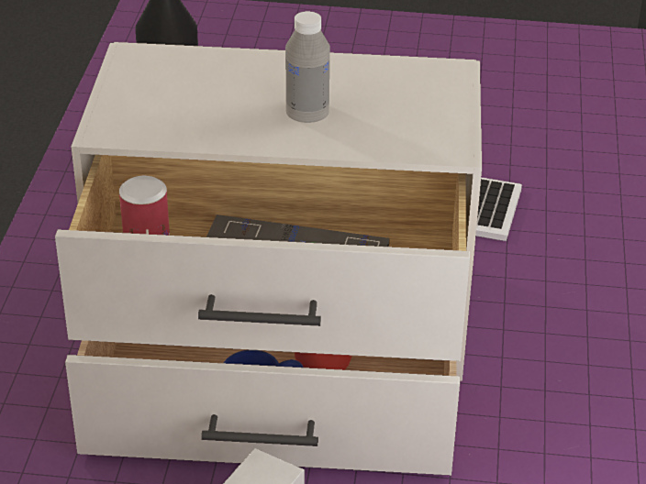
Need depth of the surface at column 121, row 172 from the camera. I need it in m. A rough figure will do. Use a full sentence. The surface at column 121, row 172 has a depth from the camera of 1.8 m.
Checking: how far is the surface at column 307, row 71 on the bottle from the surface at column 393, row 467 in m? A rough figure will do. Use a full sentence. Between the surface at column 307, row 71 on the bottle and the surface at column 393, row 467, the distance is 0.5 m.
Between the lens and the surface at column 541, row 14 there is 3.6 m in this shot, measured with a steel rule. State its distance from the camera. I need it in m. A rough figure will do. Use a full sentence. In camera coordinates, the surface at column 541, row 14 has a depth of 3.6 m.
